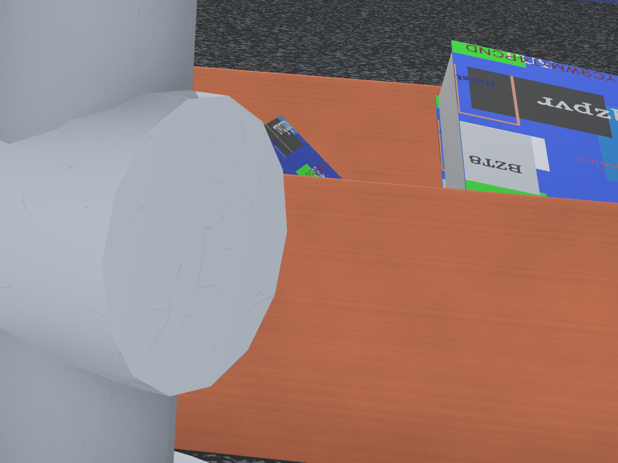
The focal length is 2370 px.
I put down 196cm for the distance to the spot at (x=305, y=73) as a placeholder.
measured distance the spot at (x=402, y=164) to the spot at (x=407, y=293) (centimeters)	40
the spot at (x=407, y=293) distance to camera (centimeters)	97
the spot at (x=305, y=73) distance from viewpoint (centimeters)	256
